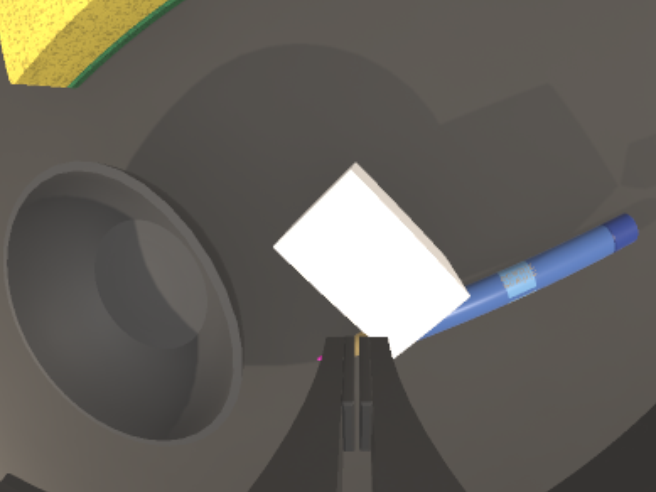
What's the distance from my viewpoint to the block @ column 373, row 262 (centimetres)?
Roughly 9.3 cm from the viewpoint.
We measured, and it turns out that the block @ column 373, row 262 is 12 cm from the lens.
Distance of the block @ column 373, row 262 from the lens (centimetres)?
I'll go with the given 12 cm.
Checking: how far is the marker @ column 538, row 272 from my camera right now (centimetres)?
That's 14.8 cm.
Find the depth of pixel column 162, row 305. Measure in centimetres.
18.5 cm.
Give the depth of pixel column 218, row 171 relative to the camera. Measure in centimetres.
It's 16.7 cm away.
